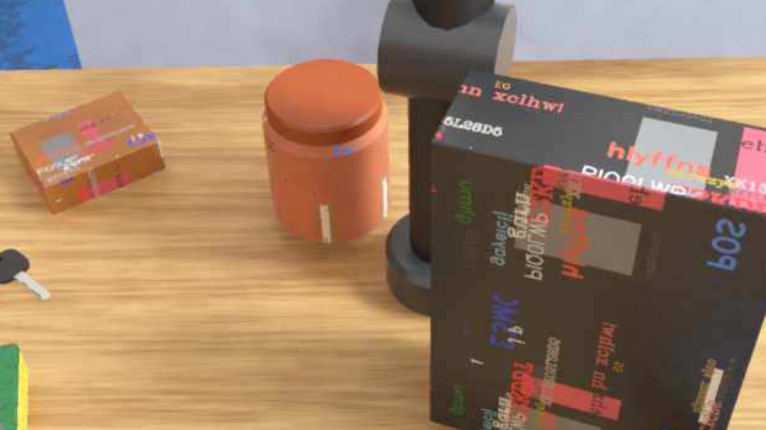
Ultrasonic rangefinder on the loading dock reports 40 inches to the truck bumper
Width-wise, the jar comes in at 3 inches.
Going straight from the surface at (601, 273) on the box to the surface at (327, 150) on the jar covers 9 inches.
